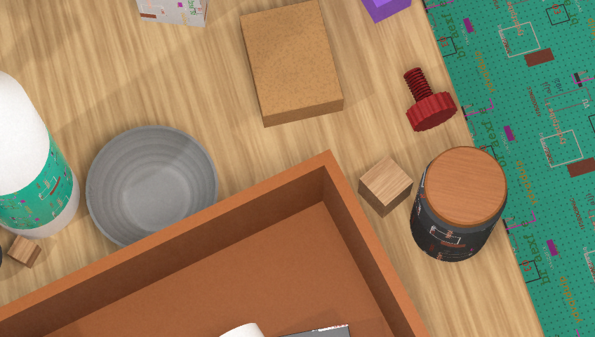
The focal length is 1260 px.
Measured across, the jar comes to 7 cm.
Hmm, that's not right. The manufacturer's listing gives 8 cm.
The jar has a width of 8 cm.
